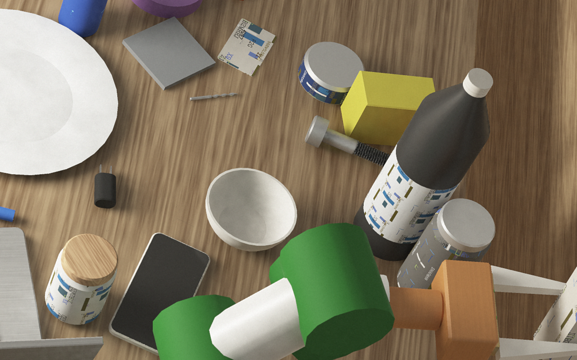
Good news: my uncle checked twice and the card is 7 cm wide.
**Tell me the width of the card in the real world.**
7 cm.

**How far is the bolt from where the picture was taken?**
289 cm.

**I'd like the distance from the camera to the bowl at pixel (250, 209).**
278 cm.

